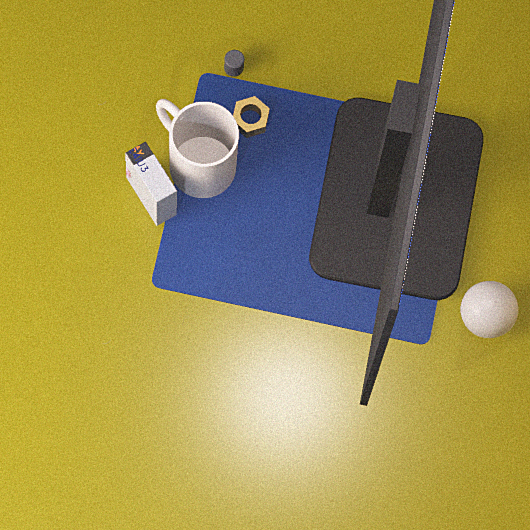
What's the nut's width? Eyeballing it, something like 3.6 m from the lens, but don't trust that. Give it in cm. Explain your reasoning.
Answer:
Depth ~ 269.4 cm
Edge pixels: (236, 121), (268, 111)
Size in the image = sqrt((268 - 236)**2 + (121 - 111)**2) = 34 px
Focal length ~ 2380 px
Physical size = depth * size in the image / focal length = 269.4 * 34 / 2380 = 3.8 cm
